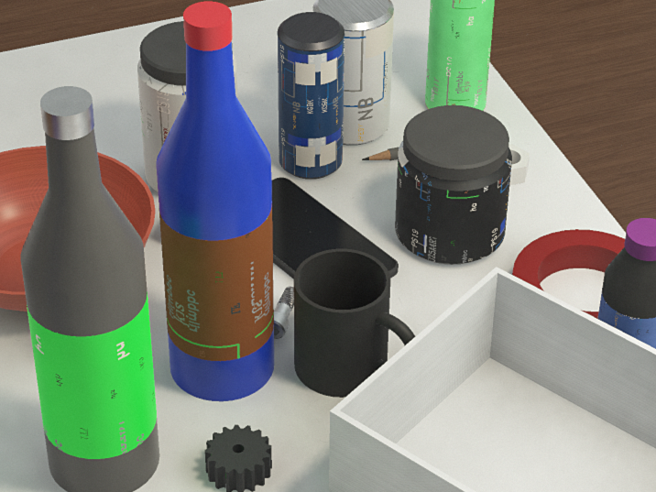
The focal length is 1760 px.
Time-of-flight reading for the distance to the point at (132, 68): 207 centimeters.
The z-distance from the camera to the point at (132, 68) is 207 centimeters.
